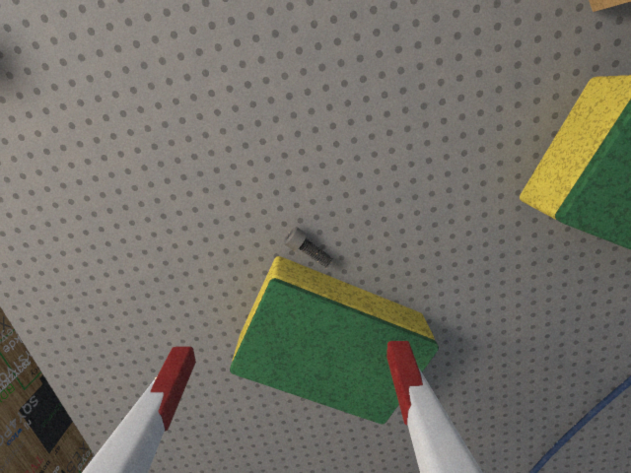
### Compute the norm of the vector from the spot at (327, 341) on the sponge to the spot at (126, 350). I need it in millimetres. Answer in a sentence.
From the spot at (327, 341) on the sponge to the spot at (126, 350) it is 143 millimeters.

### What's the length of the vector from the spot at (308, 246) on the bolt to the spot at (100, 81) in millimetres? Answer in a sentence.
The Euclidean distance from the spot at (308, 246) on the bolt to the spot at (100, 81) measures 137 millimeters.

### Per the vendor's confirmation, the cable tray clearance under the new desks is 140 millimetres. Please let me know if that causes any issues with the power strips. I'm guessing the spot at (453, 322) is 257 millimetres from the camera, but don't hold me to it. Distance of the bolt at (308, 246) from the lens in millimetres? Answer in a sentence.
The scene depth at the bolt at (308, 246) is 208 millimeters.

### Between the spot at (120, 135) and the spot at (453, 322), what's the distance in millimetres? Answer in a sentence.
The direct distance between the spot at (120, 135) and the spot at (453, 322) works out to 229 millimeters.

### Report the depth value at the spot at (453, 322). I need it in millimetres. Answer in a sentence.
Seen from the camera, the spot at (453, 322) lies at a depth of 240 millimeters.

